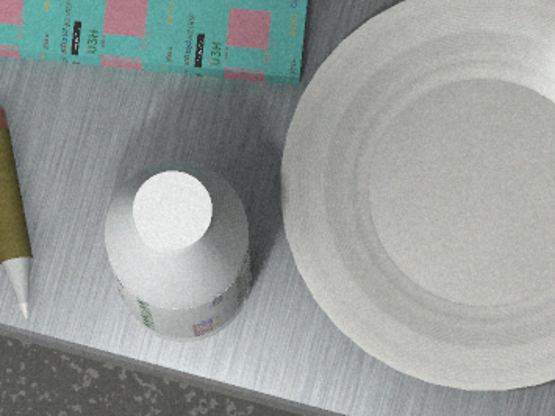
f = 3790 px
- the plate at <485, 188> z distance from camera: 1.61 meters
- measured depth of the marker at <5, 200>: 1.6 meters
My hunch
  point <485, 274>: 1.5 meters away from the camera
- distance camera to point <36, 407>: 2.34 meters
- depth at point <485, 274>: 1.6 meters
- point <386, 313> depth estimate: 1.59 meters
